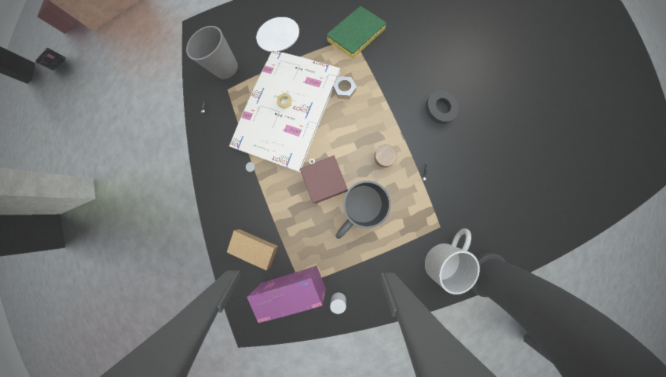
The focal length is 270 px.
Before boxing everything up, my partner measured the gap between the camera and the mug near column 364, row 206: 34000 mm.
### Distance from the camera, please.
34000 mm can't be right. It looks like about 486 mm.

